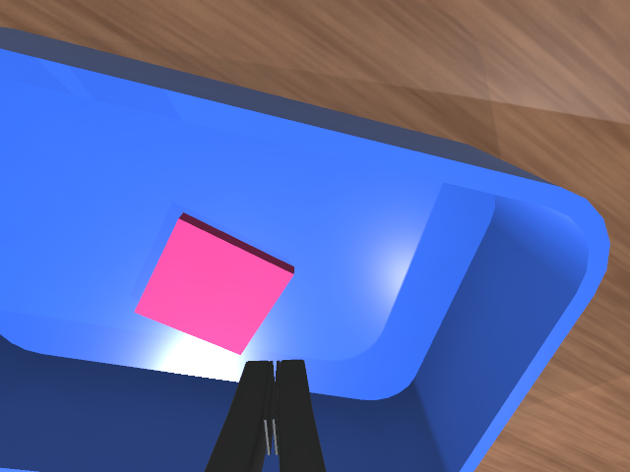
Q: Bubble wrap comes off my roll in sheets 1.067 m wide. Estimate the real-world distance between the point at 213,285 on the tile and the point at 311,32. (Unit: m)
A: 0.13
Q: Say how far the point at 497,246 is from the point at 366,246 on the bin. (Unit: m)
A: 0.065
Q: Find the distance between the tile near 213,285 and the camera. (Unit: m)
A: 0.19
